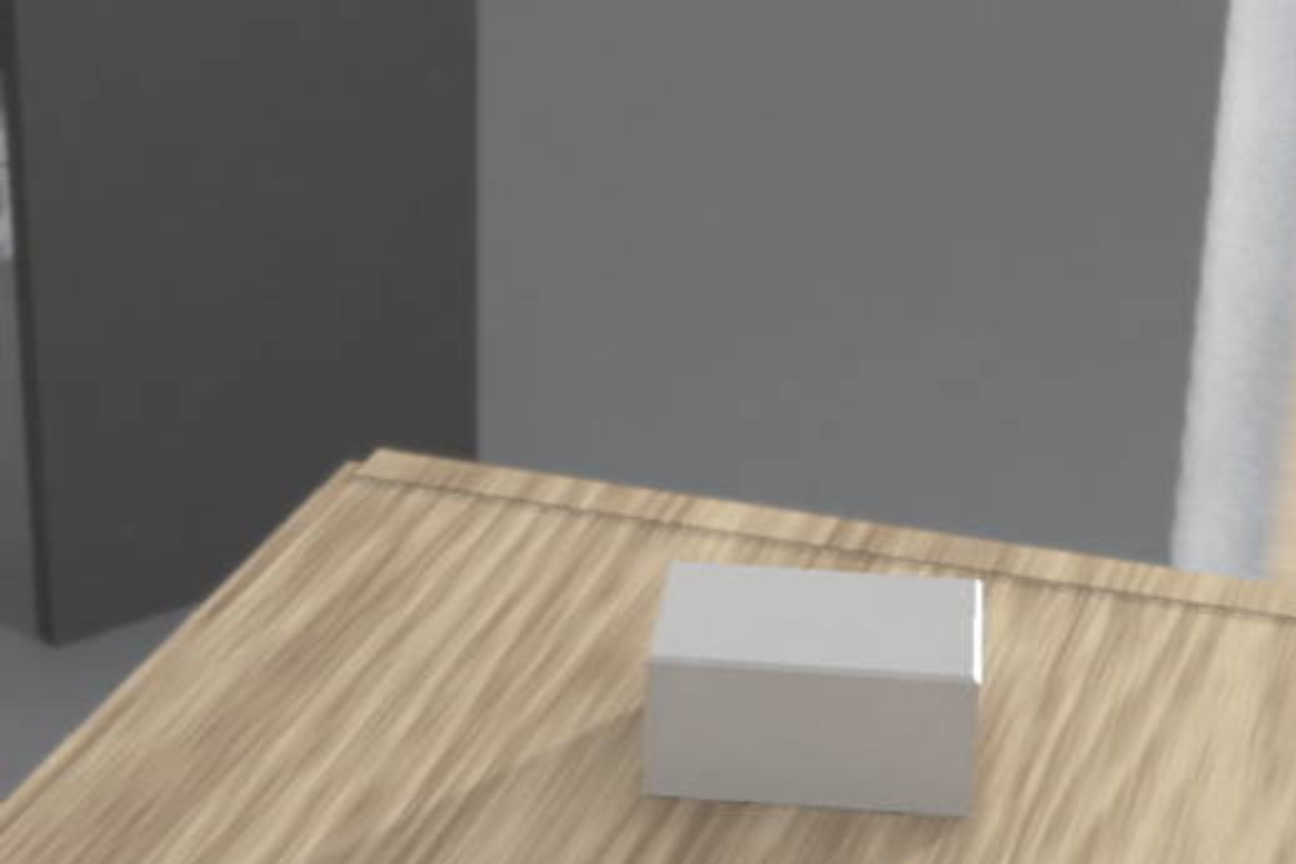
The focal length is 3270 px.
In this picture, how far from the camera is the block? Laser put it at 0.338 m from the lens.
0.338 m
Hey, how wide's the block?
0.035 m
